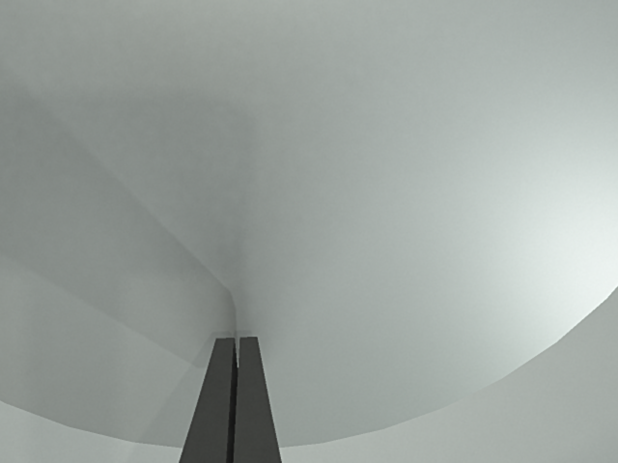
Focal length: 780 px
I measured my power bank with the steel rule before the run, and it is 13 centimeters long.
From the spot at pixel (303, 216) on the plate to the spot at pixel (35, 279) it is 4.5 centimeters.
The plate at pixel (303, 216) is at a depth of 12.3 centimeters.
